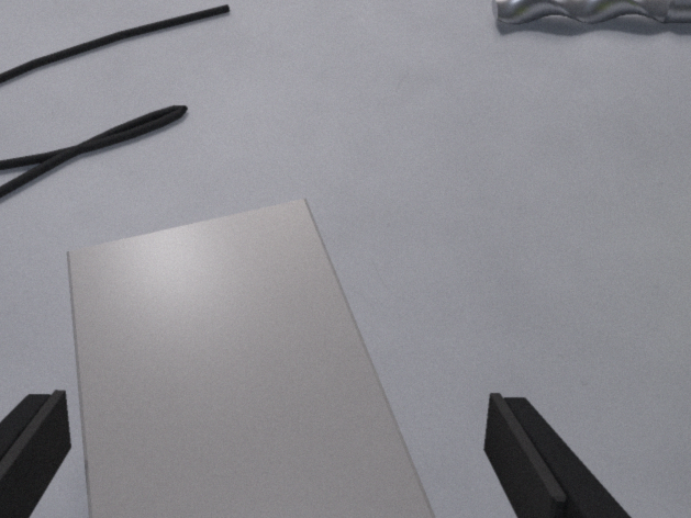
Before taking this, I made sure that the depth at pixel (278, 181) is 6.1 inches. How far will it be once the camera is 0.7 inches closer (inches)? That comes to 5.4 inches.
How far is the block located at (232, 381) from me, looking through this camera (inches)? It's 3.3 inches away.
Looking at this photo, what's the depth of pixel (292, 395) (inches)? 3.3 inches from the camera.
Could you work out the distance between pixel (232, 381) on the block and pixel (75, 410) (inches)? It comes to 2 inches.
